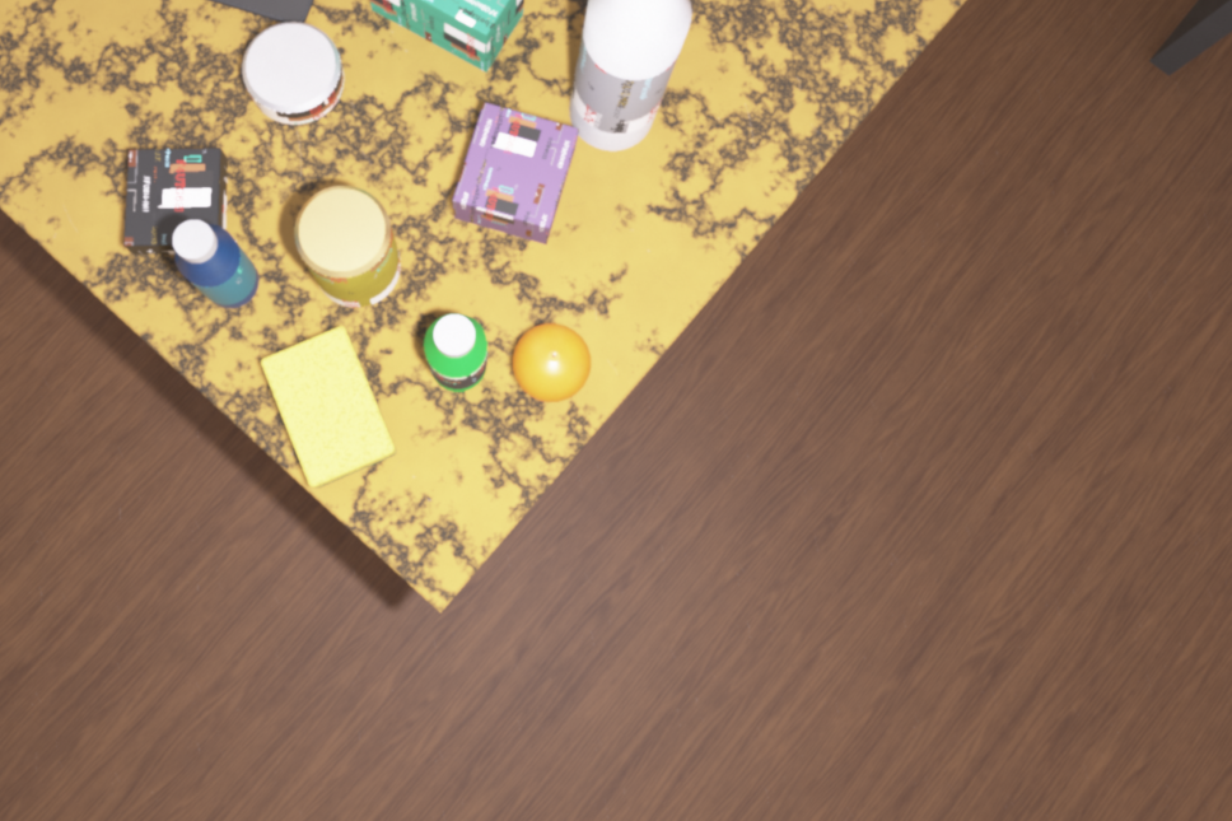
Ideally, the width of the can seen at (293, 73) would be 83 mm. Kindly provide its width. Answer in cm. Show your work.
Depth: about 96.5 cm
Edges: (250, 94), (338, 50)
Span in the image = sqrt((338 - 250)^2 + (94 - 50)^2) = 98 px
Focal length: about 1120 px
Actual span = depth * span in the image / focal length = 96.5 * 98 / 1120 = 8.4 cm
